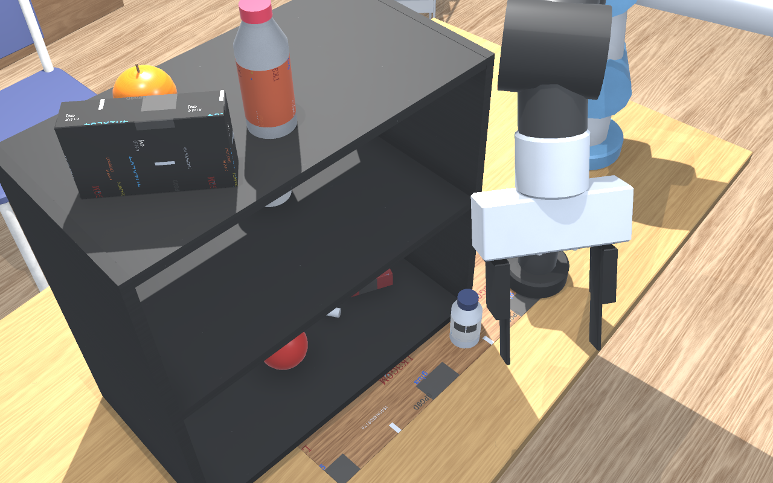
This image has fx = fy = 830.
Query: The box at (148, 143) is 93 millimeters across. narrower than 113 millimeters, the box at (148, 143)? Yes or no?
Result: Yes.
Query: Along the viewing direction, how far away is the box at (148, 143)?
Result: 745 millimeters.
